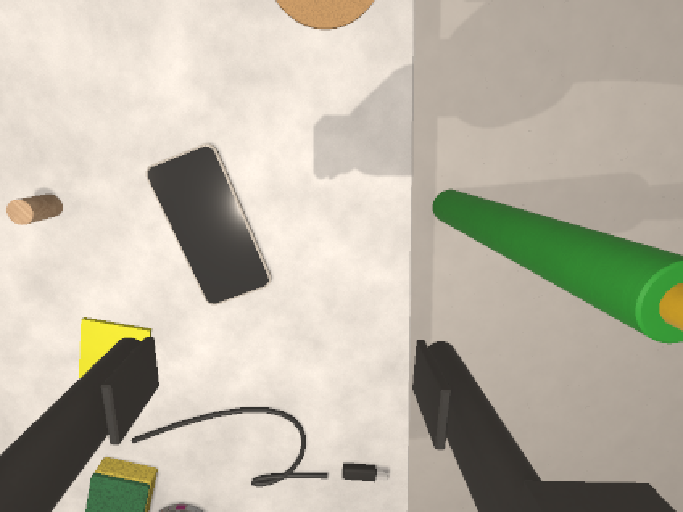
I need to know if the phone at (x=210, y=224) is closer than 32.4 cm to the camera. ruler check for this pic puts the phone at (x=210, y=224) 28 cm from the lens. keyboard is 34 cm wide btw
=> yes
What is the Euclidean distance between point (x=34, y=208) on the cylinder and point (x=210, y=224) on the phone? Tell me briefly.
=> 11.4 cm
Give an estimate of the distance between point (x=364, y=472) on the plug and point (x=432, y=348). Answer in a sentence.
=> I get 31 cm.
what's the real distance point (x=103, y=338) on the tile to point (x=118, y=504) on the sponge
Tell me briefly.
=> 14.8 cm
